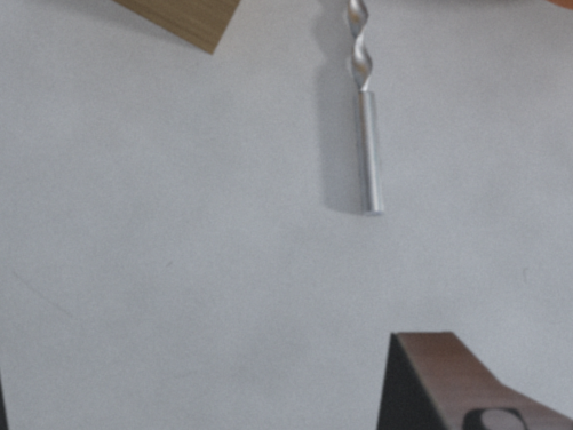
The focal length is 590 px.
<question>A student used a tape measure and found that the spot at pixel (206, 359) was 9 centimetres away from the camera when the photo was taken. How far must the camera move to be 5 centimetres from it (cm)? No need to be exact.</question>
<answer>4 centimetres.</answer>
